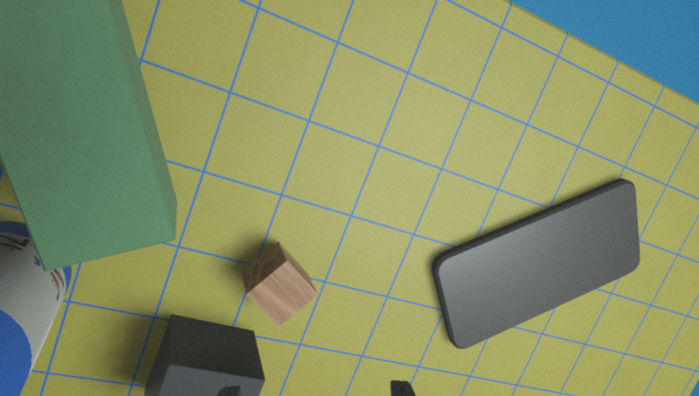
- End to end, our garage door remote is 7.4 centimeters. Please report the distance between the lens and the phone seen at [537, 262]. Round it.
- 34 centimeters
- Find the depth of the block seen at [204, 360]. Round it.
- 26 centimeters
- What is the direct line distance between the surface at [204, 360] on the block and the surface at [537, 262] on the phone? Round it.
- 22 centimeters
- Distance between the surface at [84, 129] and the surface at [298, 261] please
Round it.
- 14 centimeters
